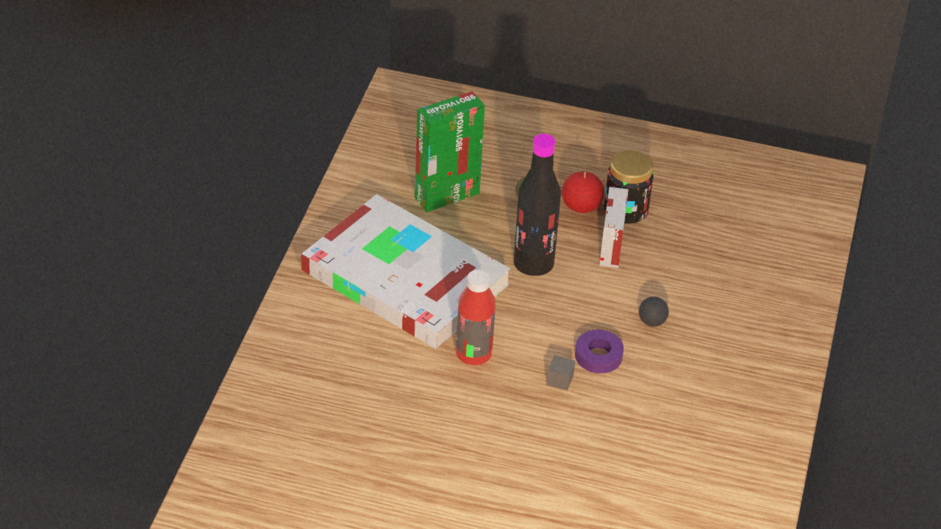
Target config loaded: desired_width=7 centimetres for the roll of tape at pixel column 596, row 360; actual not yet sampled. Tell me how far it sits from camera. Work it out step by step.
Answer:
Real span ≈ 6.6 cm
Edge pixels: (575, 351), (623, 351)
Span in the image = 623 - 575 = 48 px
Focal length ≈ 2020 px
Distance from the camera = focal length * real span / span in the image = 2020 * 6.6 / 48 = 277.8 cm
